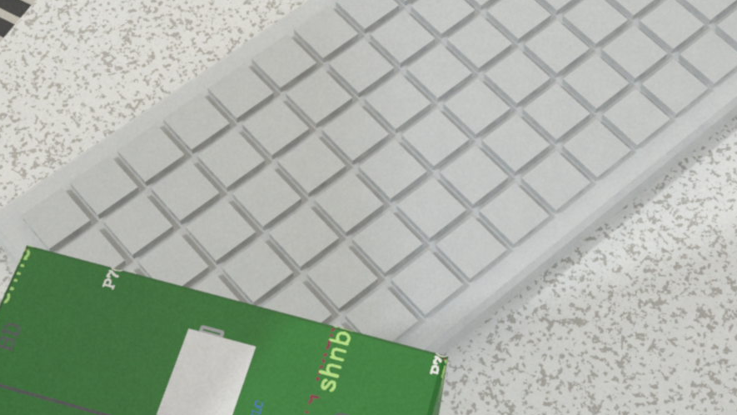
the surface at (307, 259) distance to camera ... 438 millimeters
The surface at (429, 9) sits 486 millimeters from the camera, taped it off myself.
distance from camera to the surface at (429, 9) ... 486 millimeters
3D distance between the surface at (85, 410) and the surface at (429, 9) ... 297 millimeters
